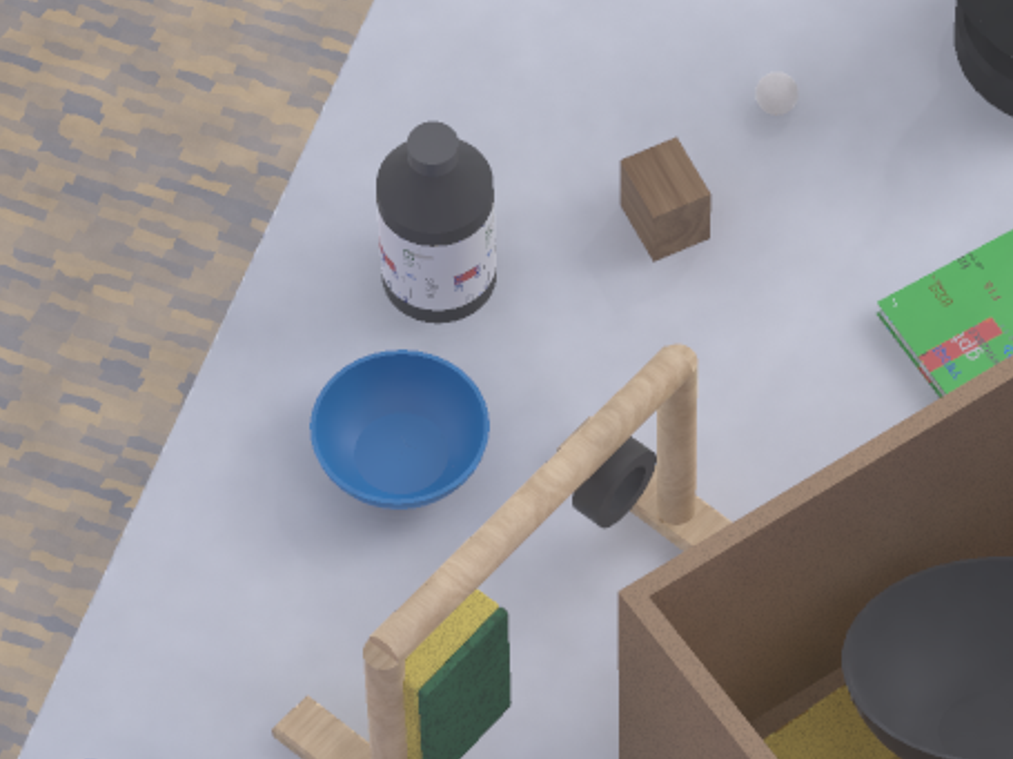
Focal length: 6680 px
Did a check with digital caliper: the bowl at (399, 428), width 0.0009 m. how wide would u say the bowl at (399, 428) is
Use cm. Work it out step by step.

0.0009 m can't be right, so I'll go by the picture.
Depth ≈ 390.3 cm
Opposite edges: (310, 429), (488, 429)
Apparent size = 488 - 310 = 178 px
Physical size = depth · apparent size / focal length = 390.3 · 178 / 6680 = 10.4 cm
